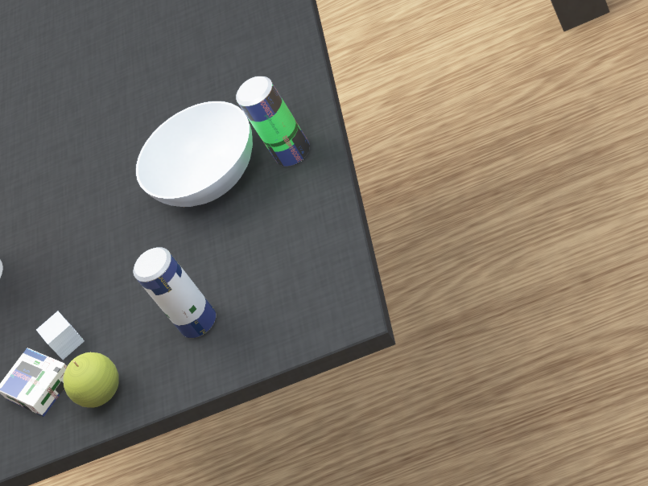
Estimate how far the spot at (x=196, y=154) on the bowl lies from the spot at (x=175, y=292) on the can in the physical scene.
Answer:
0.34 m.
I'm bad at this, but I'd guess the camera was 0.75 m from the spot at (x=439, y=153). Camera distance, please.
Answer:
3.04 m.
